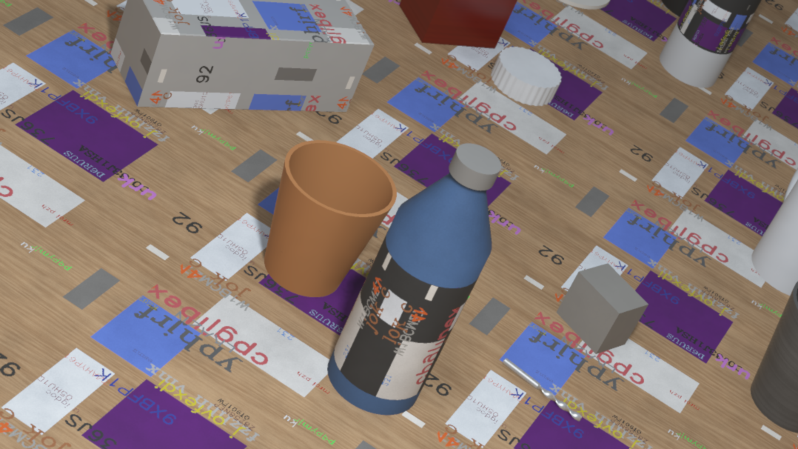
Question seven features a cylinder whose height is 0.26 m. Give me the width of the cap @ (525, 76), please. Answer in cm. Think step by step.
Distance from the camera ≈ 158.1 cm
Endpoints: (496, 61), (555, 91)
Size in the image = √((555 - 496)² + (91 - 61)²) = 66 px
Focal length ≈ 1810 px
True size = distance from the camera · size in the image / focal length = 158.1 · 66 / 1810 = 5.8 cm
